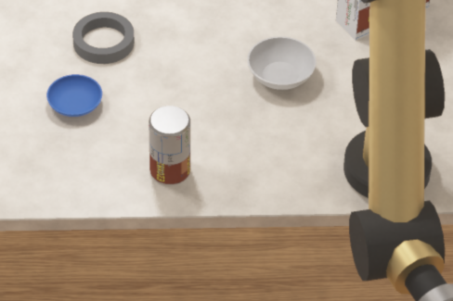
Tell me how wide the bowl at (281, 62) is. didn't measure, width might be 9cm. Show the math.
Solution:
Depth ≈ 273.7 cm
Endpoints: (251, 47), (309, 76)
Size in pixels = √((309 - 251)² + (76 - 47)²) = 65 px
Focal length ≈ 1610 px
Real size = depth × size in pixels / focal length = 273.7 × 65 / 1610 = 11.1 cm
